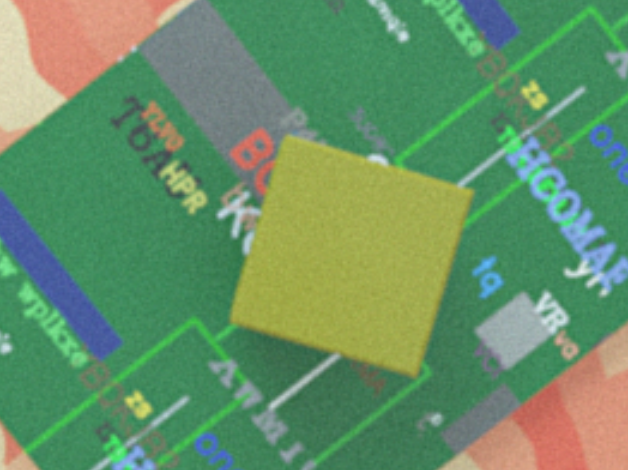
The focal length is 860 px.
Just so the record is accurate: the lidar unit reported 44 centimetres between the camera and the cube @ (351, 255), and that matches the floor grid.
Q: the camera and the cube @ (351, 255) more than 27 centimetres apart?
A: yes
